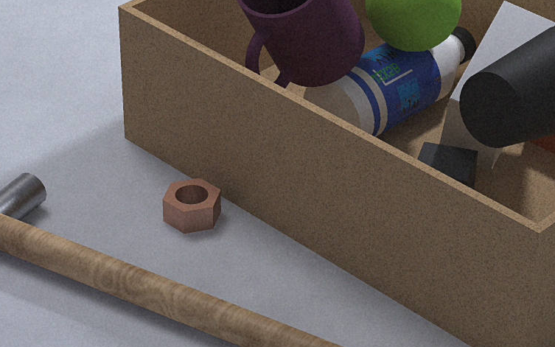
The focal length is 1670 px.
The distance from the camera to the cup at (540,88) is 113.1 centimeters.
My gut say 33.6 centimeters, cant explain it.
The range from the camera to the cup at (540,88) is 113.1 centimeters.
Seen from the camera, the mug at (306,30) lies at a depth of 122.6 centimeters.
